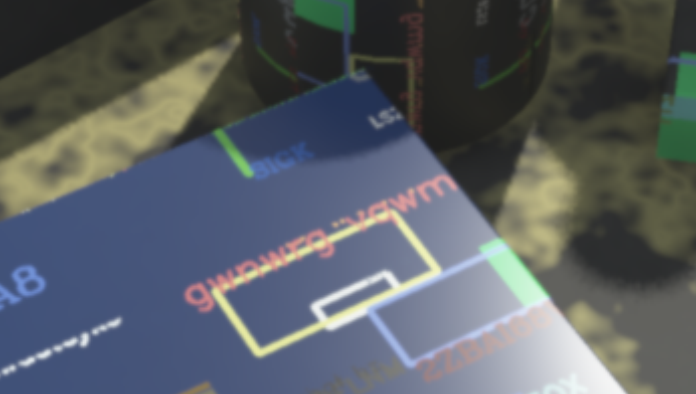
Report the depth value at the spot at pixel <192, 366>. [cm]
49.5 centimeters

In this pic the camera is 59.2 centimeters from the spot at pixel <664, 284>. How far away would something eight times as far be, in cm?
473.6 centimeters

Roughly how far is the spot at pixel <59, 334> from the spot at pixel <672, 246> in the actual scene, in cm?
17 centimeters

